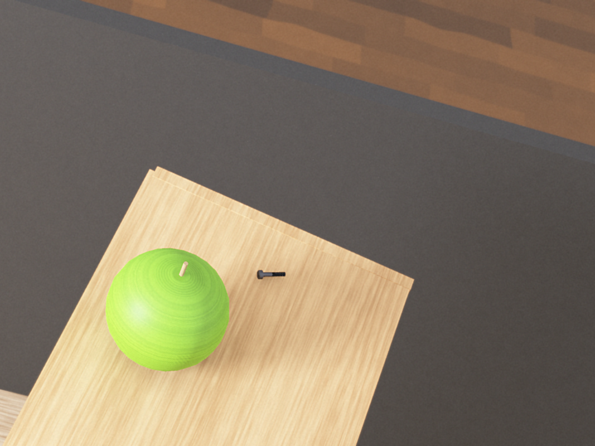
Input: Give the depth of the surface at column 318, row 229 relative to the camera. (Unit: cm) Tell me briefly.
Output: That's 145.1 cm.
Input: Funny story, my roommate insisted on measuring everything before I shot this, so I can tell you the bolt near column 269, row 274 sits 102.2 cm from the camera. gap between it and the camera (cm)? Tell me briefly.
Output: Based on your figure, 102.2 cm.
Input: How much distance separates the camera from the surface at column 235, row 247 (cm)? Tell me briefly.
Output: It's 103.3 cm away.
